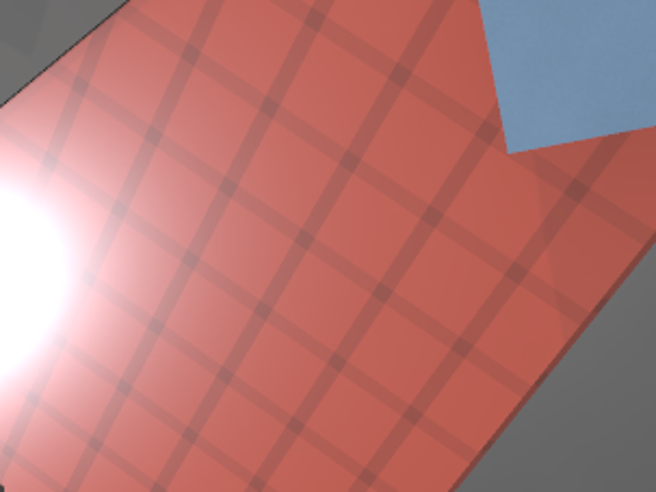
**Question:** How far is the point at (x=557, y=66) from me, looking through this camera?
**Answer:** Estimated at 20.9 centimeters.

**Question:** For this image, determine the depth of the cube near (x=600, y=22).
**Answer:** Roughly 20.4 centimeters.

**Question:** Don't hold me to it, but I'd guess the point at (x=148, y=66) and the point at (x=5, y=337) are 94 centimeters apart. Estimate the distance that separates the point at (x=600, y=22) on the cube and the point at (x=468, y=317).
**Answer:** 9.7 centimeters

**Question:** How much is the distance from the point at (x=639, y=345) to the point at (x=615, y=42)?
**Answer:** 105.7 centimeters or so.

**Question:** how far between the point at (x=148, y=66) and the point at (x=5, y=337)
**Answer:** About 11 centimeters.

